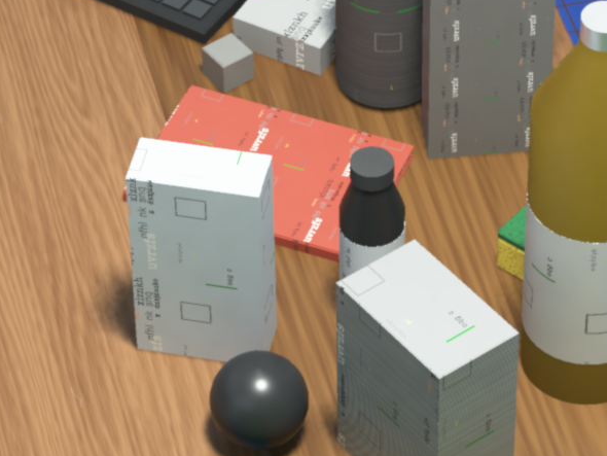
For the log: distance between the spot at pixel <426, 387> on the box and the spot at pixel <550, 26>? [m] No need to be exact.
0.4 m

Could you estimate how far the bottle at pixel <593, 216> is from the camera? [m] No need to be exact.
2.3 m

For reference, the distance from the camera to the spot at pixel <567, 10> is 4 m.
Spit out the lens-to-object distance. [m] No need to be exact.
4 m

